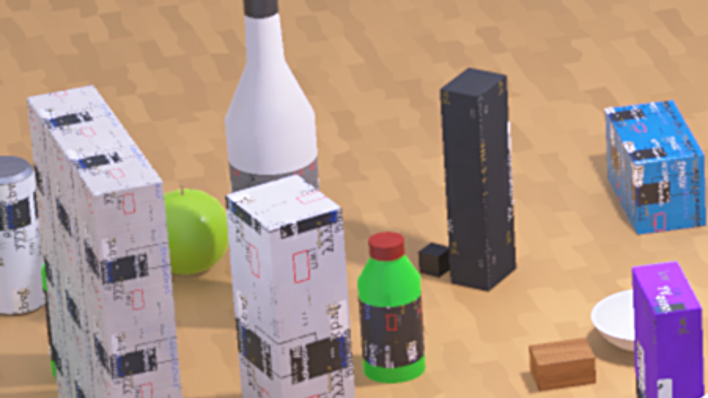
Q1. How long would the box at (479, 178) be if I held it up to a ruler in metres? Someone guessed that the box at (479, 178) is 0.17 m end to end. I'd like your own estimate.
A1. about 0.2 m

